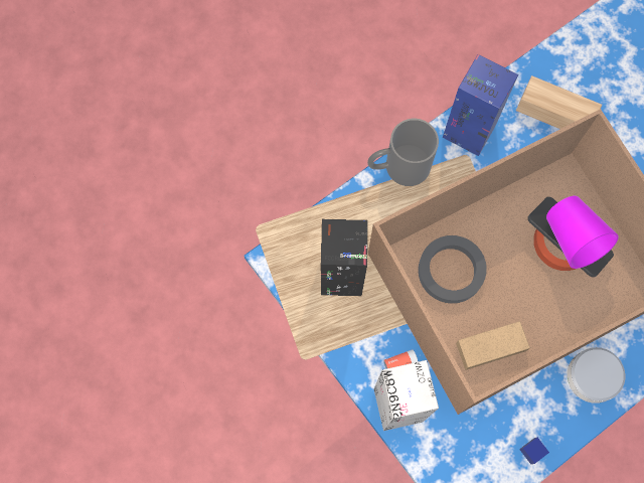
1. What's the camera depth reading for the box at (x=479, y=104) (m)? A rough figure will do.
1.4
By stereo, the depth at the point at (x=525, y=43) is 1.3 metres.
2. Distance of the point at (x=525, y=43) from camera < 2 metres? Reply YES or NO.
YES
